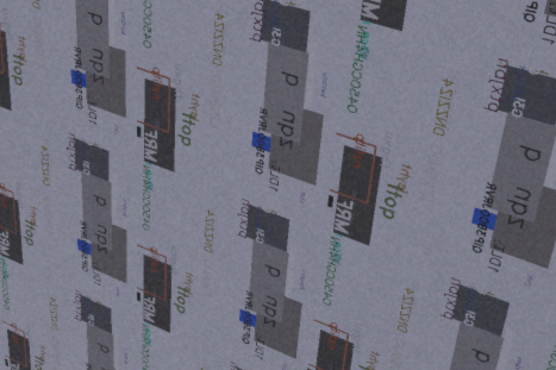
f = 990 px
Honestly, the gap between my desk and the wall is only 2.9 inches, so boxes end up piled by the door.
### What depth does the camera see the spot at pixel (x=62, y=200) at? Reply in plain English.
Looks like 10.2 inches.

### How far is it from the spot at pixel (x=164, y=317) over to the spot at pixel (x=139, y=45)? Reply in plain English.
Around 3 inches.

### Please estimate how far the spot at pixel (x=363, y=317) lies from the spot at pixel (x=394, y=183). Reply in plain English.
Close to 1.5 inches.

